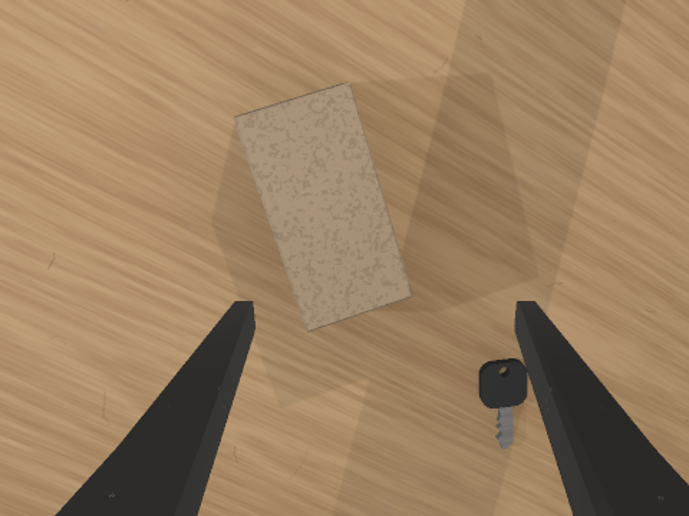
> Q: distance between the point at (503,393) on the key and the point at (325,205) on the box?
about 4.3 inches
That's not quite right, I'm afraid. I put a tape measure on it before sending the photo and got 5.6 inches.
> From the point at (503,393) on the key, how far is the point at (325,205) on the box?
5.6 inches
